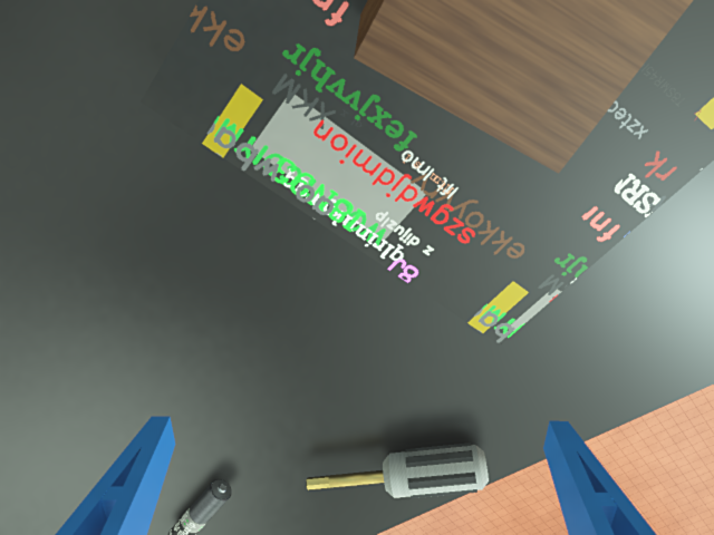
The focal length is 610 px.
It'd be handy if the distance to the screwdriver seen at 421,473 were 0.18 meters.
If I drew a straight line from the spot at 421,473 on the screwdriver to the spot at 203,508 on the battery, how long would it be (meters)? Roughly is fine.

0.1

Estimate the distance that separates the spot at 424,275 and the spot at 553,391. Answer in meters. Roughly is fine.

0.09

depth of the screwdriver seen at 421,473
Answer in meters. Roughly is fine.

0.25

